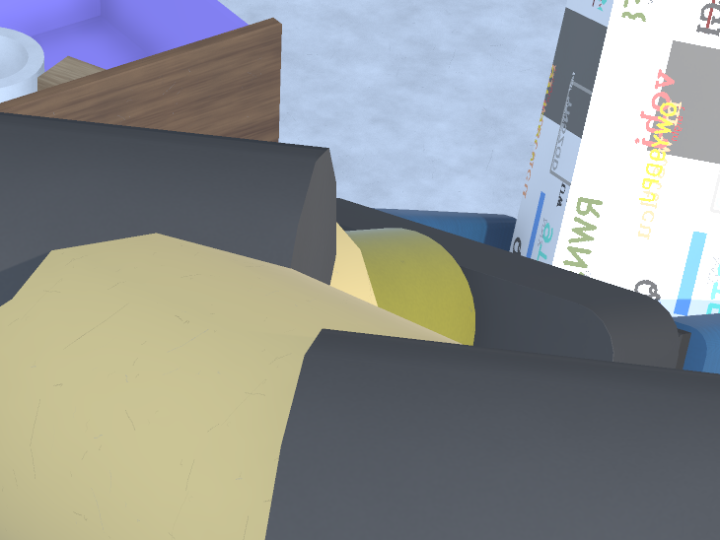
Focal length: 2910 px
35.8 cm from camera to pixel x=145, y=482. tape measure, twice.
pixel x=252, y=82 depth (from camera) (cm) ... 176.6
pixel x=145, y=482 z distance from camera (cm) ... 35.8
